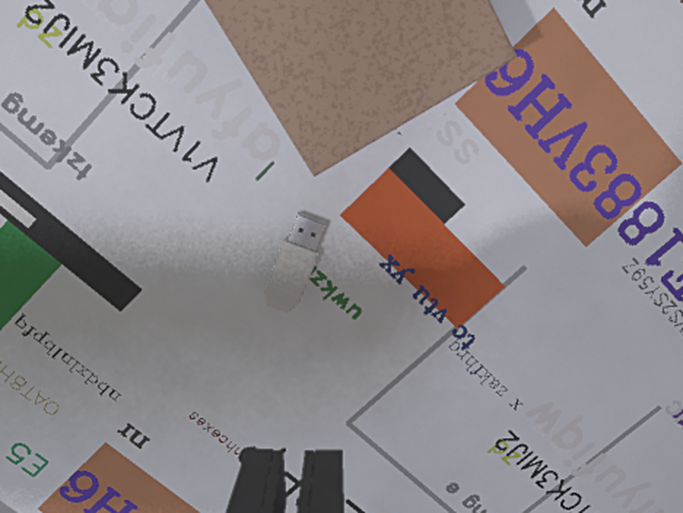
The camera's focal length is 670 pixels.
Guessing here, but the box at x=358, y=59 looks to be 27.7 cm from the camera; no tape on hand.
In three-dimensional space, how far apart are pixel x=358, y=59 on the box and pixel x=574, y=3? about 9.6 cm
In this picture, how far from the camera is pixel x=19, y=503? about 32.1 cm
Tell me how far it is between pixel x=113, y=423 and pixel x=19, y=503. about 6.4 cm
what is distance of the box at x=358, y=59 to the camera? about 21.2 cm
